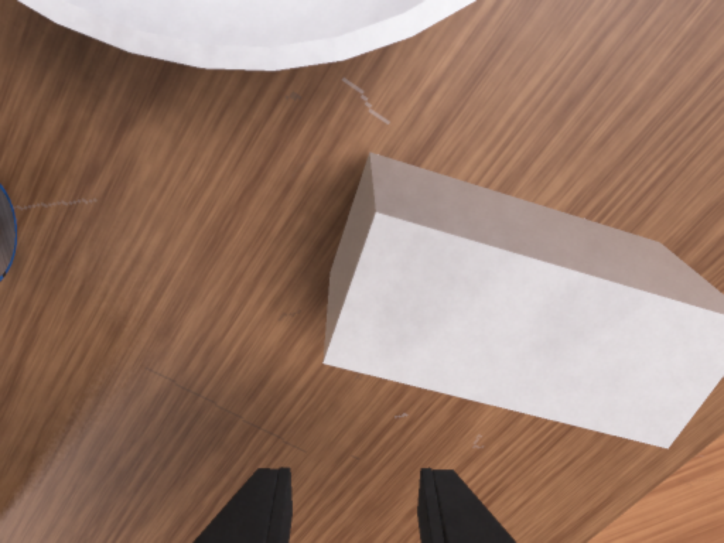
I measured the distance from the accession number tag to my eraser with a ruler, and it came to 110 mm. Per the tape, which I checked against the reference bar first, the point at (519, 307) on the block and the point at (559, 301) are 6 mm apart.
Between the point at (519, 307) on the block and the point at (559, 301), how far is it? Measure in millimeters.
6 mm
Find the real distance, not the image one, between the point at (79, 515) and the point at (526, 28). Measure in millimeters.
160 mm
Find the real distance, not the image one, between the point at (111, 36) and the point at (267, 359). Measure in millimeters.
80 mm
